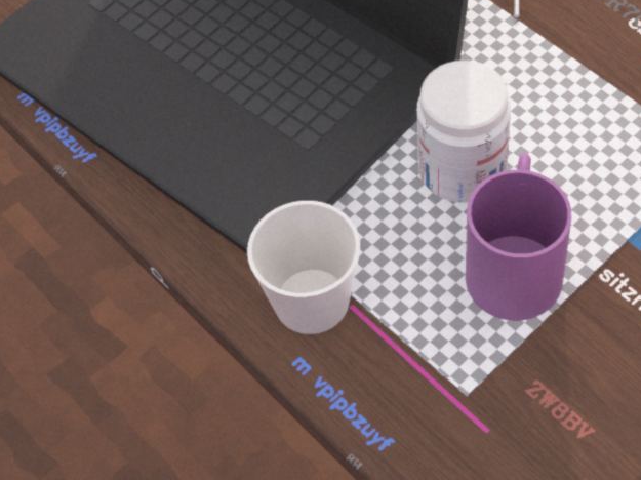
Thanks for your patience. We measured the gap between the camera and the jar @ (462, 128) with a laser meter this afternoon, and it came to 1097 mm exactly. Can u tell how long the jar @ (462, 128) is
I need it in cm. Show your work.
Depth = 109.7 cm (from the question)
Edges: (464, 61), (464, 202)
Apparent size = 202 - 61 = 141 px
Focal length ~ 1390 px
Actual size = depth * apparent size / focal length = 109.7 * 141 / 1390 = 11.1 cm
